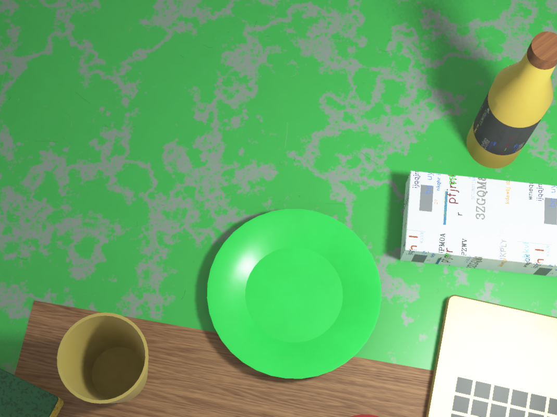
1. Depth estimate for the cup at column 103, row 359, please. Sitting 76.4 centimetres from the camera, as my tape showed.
The answer is 76.4 centimetres.
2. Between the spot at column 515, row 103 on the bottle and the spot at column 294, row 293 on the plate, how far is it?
Straight line: 22.7 centimetres.
